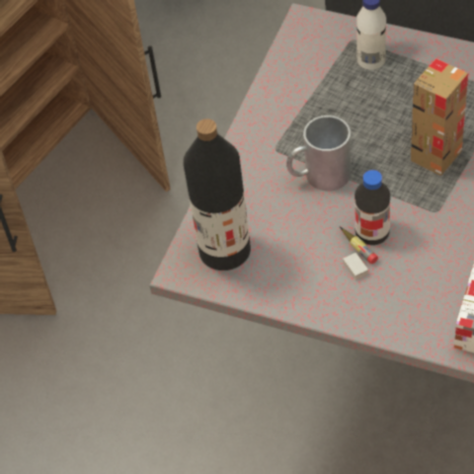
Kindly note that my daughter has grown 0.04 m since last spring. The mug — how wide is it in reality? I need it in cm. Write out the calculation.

Distance from the camera ~ 221.6 cm
Opposite edges: (290, 153), (350, 153)
Size in pixels = 350 - 290 = 60 px
Focal length ~ 1310 px
True size = distance from the camera * size in pixels / focal length = 221.6 * 60 / 1310 = 10.1 cm
